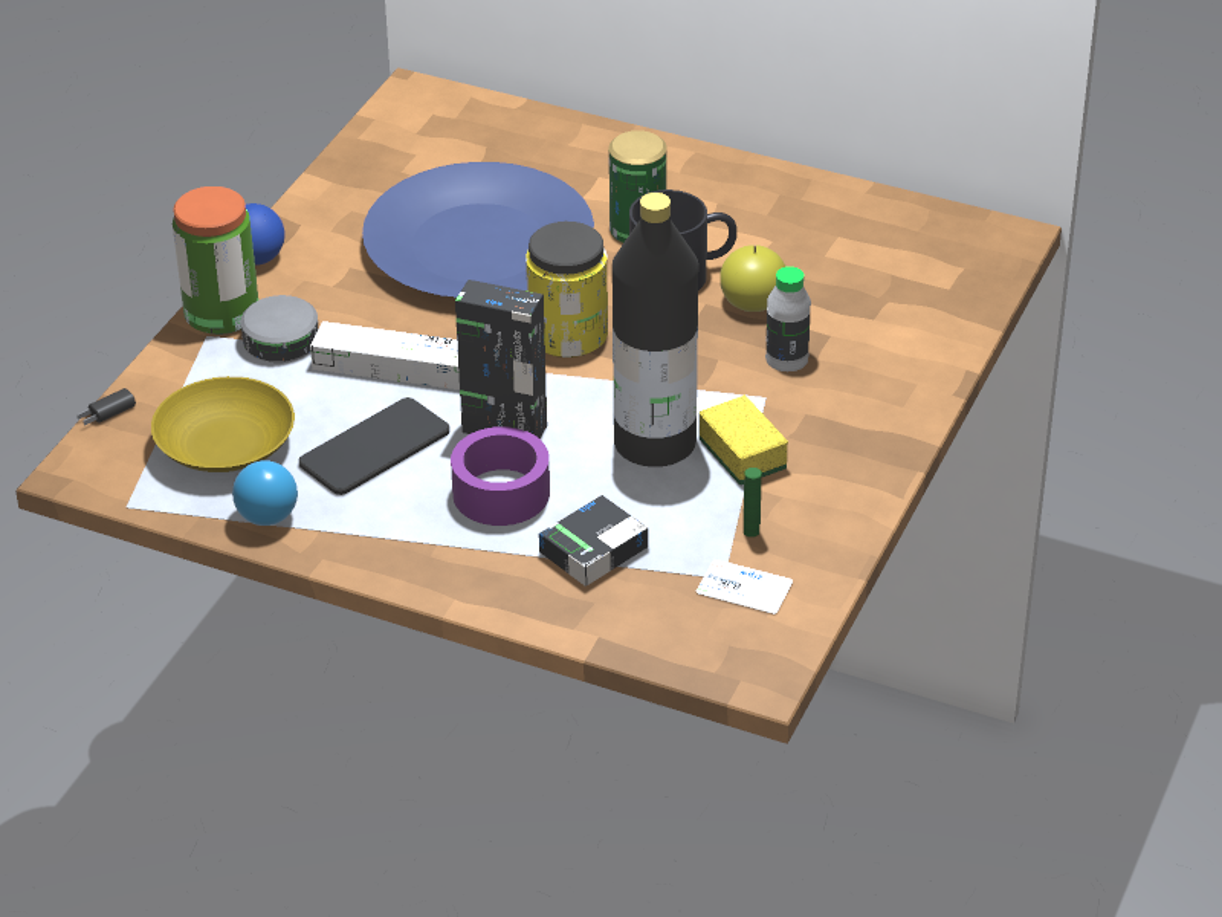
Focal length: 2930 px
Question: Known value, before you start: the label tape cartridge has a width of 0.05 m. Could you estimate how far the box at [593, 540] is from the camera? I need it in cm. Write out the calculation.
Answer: Physical size ≈ 9.3 cm
Endpoints: (556, 563), (631, 516)
Size in the image = √((631 − 556)² + (563 − 516)²) = 89 px
Distance from the camera = focal length × physical size / size in the image = 2930 × 9.3 / 89 = 306.2 cm
